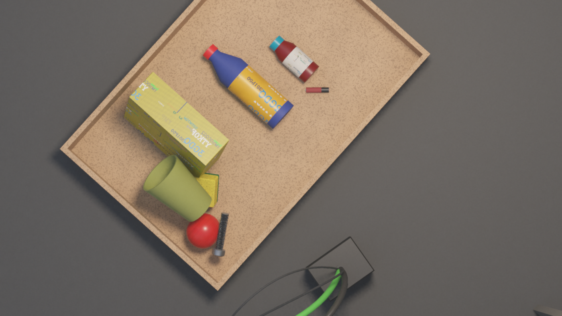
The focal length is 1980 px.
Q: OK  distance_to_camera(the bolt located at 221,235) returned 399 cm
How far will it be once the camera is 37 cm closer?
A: That would be 362 cm.
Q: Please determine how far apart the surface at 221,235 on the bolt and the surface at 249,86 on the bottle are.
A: I get 31 cm.
